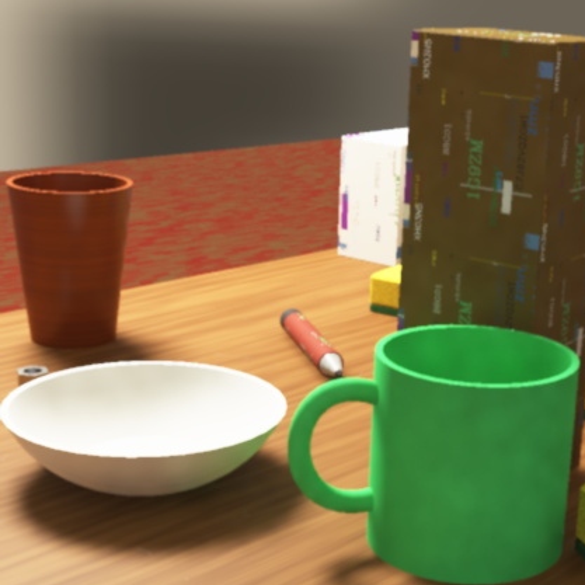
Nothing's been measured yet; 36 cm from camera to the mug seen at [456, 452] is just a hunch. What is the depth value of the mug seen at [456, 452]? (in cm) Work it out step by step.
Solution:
Physical span: about 11.8 cm
Opposite edges: (288, 438), (568, 463)
Span in the image = sqrt((568 - 288)^2 + (463 - 438)^2) = 281 px
Focal length: about 1270 px
Depth = focal length * physical span / span in the image = 1270 * 11.8 / 281 = 53.3 cm
